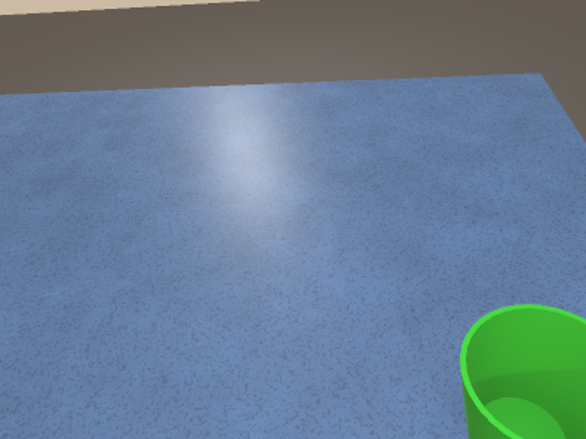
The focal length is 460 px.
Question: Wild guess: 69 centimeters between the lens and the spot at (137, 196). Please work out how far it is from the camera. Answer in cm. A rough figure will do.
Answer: 53 centimeters

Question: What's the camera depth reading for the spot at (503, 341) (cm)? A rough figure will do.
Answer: 25 centimeters

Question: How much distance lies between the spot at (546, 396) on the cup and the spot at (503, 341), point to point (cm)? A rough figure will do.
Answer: 5 centimeters

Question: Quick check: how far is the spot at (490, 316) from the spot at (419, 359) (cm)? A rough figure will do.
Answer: 9 centimeters

